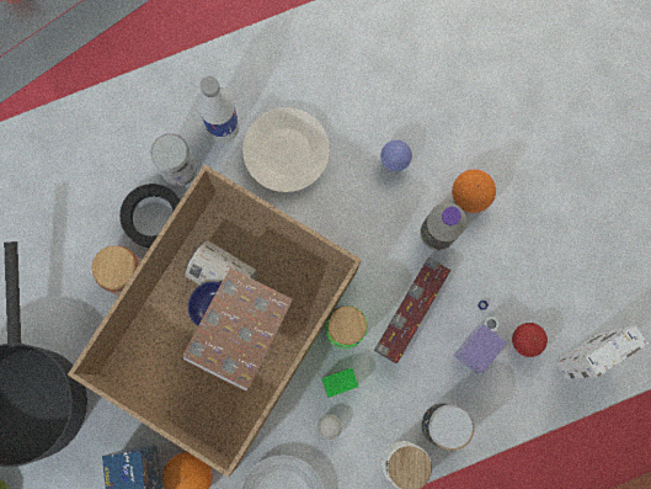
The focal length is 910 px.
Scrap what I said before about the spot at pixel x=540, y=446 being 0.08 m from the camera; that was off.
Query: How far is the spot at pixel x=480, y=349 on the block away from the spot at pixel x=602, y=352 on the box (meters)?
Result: They're about 0.2 m apart.
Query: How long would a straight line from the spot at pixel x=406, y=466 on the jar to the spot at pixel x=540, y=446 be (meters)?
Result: My estimate is 1.03 m.
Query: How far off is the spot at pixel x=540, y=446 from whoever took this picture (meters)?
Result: That's 2.39 m.
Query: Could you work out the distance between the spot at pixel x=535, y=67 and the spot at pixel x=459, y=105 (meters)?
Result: Estimated: 0.16 m.
